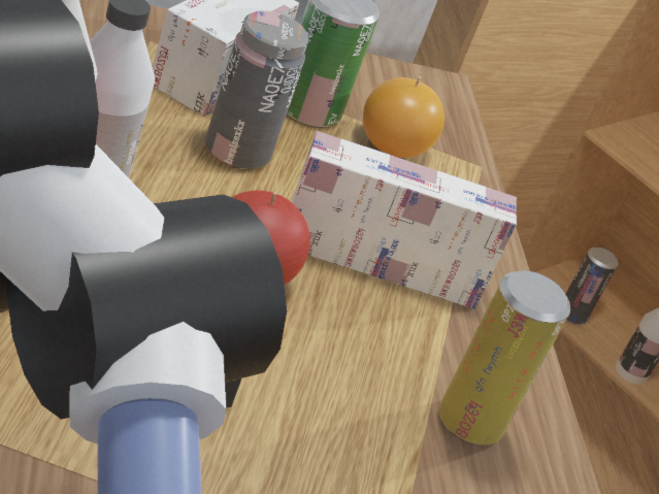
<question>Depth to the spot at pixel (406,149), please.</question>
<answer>126.7 centimetres</answer>
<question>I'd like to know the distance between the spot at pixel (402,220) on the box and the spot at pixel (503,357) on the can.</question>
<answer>18.5 centimetres</answer>
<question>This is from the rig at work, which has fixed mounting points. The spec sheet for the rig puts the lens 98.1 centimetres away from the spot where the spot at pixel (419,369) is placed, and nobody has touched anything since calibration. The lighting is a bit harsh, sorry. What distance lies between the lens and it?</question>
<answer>98.1 centimetres</answer>
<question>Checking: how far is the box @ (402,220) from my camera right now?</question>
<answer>101.7 centimetres</answer>
